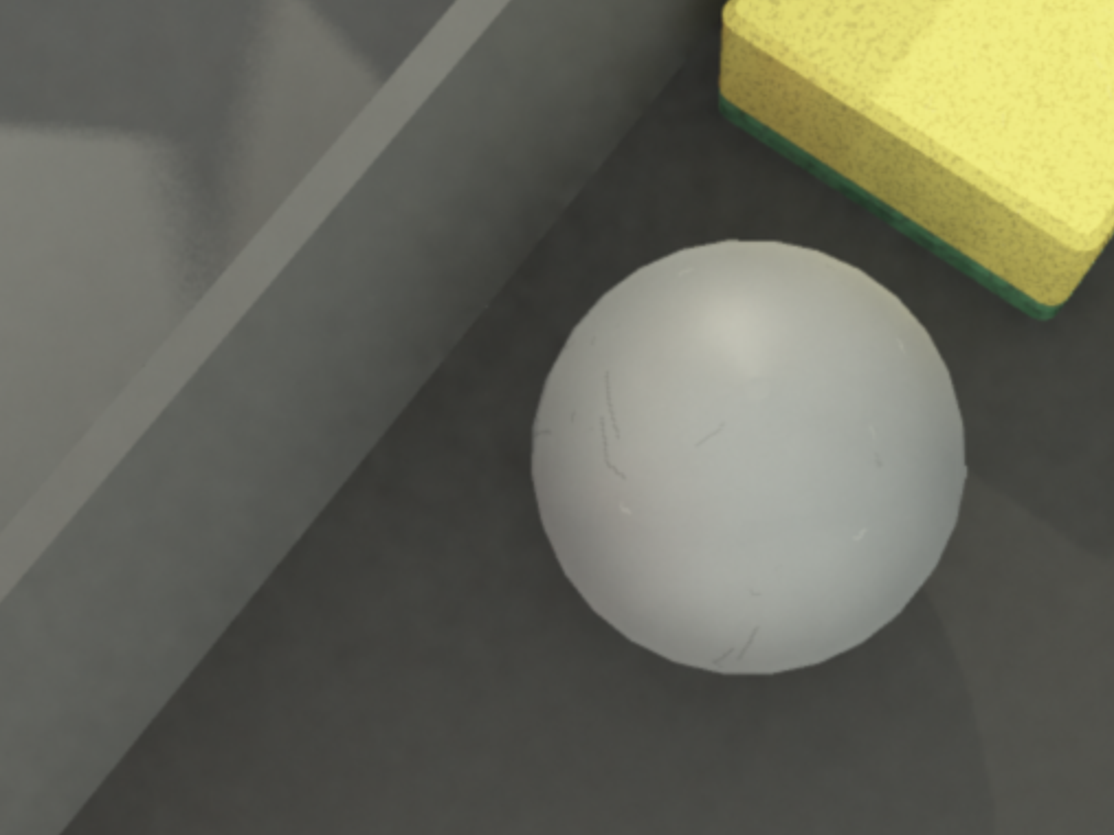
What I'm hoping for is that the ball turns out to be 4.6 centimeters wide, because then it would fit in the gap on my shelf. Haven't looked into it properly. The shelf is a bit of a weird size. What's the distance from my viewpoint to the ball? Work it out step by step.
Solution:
Actual size ≈ 6.3 cm
Opposite edges: (532, 458), (963, 458)
Apparent size = 963 - 532 = 431 px
Focal length ≈ 1610 px
Distance from the camera = focal length × actual size / apparent size = 1610 × 6.3 / 431 = 23.5 cm
